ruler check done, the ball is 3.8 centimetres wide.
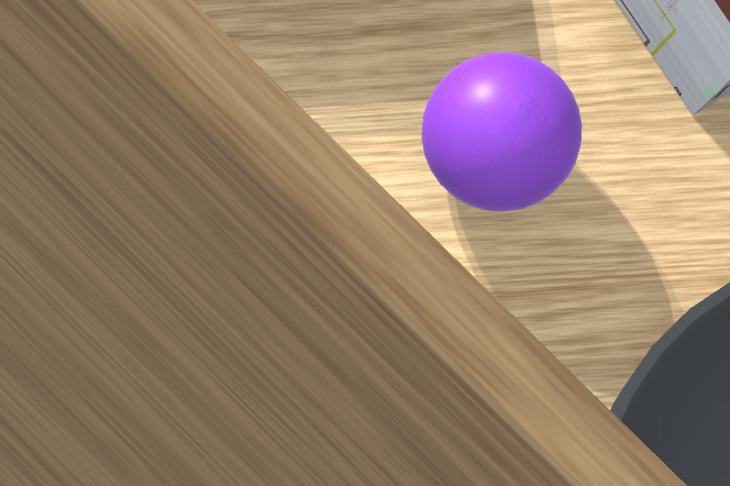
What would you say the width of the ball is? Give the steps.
Actual span = 3.8 cm (your figure)
So the width is 3.8 cm.
